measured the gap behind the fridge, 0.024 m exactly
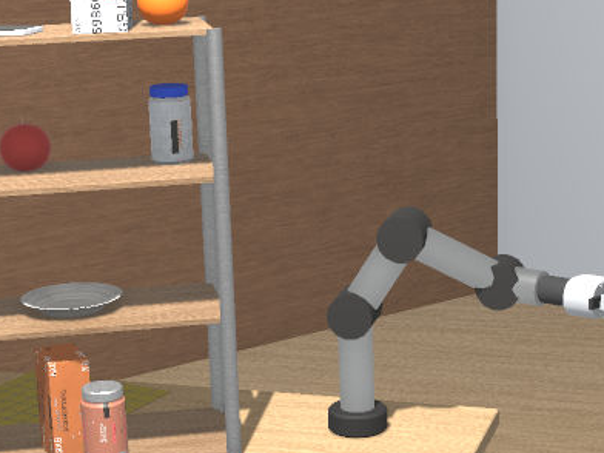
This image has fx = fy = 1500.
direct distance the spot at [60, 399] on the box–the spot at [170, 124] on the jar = 0.42 m
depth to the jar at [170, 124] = 2.15 m
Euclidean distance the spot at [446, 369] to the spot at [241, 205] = 0.92 m
